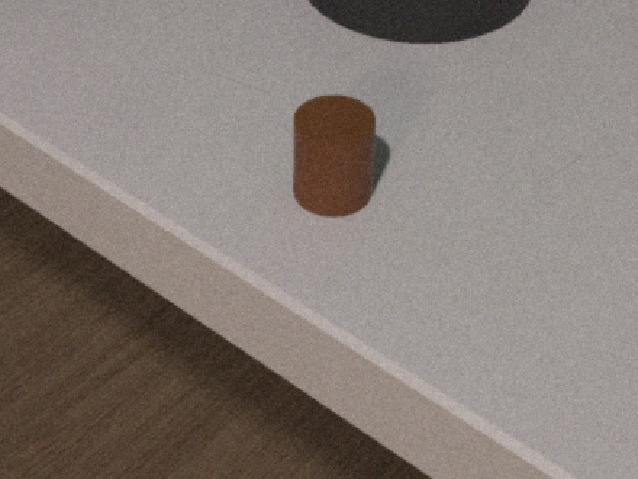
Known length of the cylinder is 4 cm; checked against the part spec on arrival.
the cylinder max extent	4 cm
